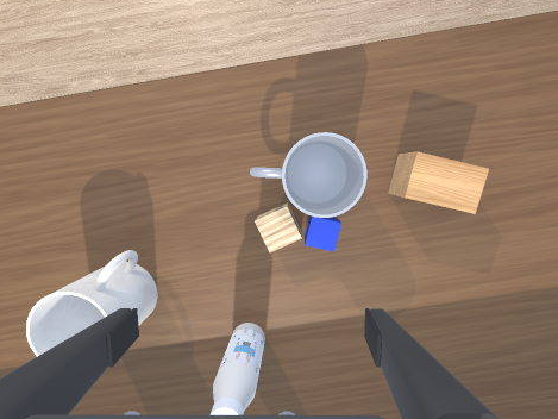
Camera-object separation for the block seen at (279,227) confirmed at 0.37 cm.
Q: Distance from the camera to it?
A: Roughly 0.369 metres. The 0.37 cm figure must have the wrong number or unit.
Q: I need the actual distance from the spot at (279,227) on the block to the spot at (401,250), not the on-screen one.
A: 0.167 metres
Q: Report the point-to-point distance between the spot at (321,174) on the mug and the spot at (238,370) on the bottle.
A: 0.24 metres
